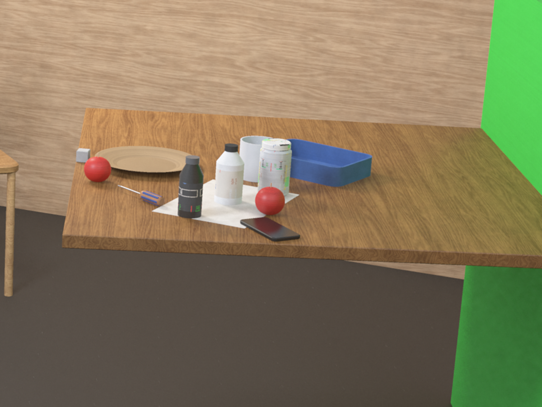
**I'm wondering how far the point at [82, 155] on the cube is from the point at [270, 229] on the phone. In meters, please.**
0.66m

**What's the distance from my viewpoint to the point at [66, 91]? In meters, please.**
6.05m

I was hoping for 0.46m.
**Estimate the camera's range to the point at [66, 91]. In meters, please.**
6.05m

